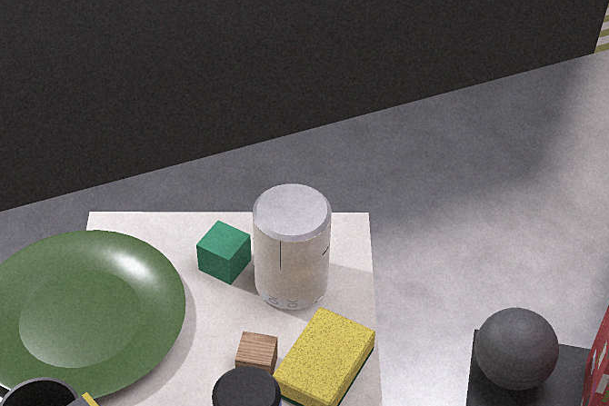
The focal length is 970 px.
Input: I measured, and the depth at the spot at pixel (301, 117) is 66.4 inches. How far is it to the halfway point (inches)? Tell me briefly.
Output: That would be 33.2 inches.
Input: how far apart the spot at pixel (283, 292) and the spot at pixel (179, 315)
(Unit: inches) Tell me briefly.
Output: Going straight from the spot at pixel (283, 292) to the spot at pixel (179, 315) covers 5 inches.
